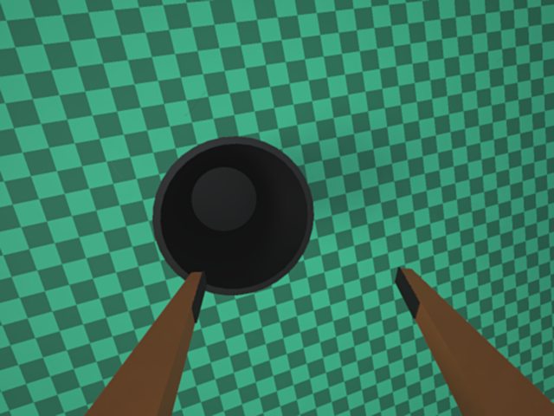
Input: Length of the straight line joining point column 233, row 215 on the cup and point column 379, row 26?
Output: Around 17 centimetres.
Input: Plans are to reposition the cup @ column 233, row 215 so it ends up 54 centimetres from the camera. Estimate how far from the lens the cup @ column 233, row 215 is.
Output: Around 20 centimetres.
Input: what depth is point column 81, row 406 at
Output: Around 20 centimetres.
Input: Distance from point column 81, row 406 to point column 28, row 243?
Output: Around 11 centimetres.
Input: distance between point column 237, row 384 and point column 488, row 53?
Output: Around 32 centimetres.
